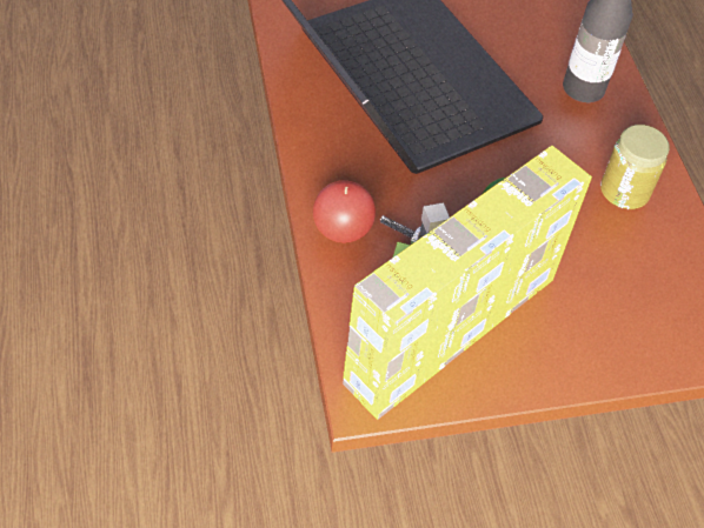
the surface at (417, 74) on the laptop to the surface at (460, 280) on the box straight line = 483 millimeters.
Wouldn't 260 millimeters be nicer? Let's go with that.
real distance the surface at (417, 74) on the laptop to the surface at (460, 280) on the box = 483 millimeters.
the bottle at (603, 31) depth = 1339 millimeters.
